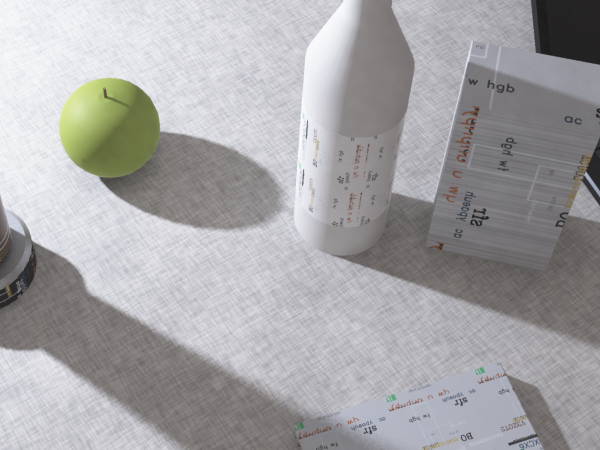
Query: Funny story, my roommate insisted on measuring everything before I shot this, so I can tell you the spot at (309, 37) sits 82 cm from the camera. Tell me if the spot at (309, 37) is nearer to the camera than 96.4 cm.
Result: Yes
